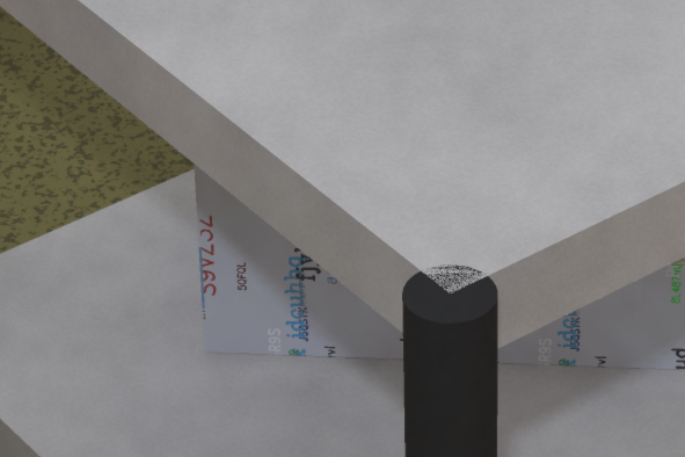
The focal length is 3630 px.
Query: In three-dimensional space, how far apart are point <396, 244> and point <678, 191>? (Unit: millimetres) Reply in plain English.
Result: 55 mm
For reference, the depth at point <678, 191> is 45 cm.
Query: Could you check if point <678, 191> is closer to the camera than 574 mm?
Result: Yes.
